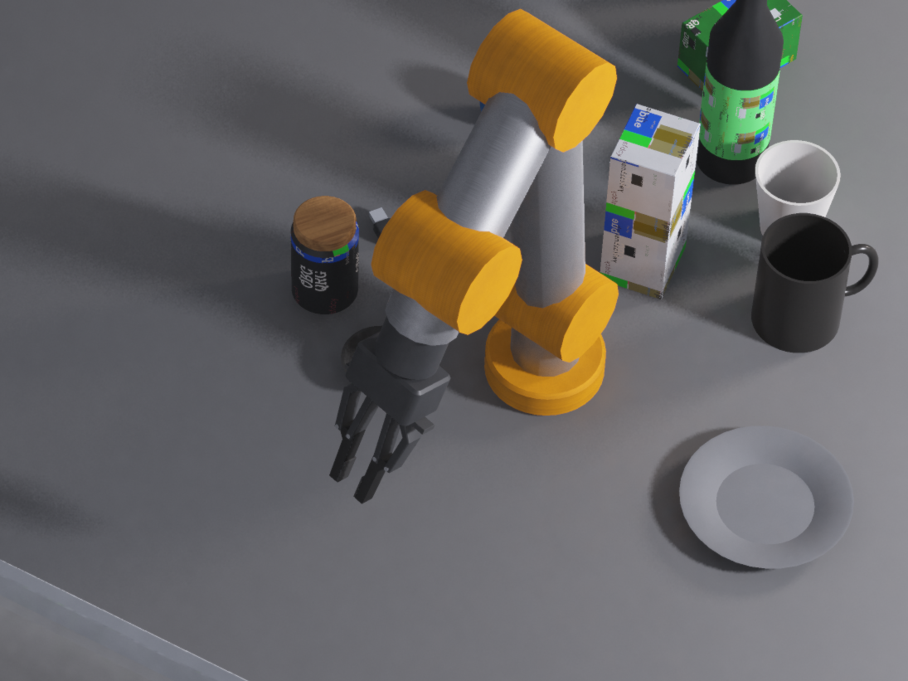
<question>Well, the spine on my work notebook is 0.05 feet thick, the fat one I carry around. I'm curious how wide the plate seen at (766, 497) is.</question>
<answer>0.6 feet</answer>
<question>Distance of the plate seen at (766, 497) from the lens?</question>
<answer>12.3 feet</answer>
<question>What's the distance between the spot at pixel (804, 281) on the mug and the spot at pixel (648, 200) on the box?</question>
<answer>0.6 feet</answer>
